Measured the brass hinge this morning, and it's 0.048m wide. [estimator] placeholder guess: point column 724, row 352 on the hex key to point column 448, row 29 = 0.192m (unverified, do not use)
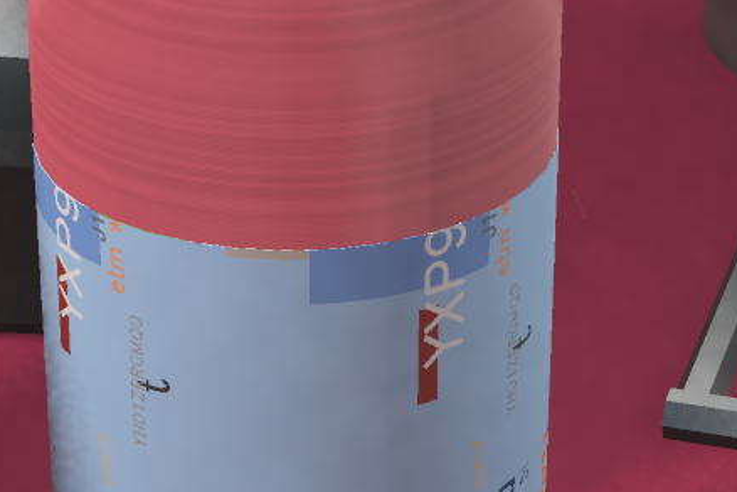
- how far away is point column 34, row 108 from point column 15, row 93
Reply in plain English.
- Roughly 0.15m in a straight line.
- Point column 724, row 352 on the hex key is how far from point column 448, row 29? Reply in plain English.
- Looks like 0.165m.
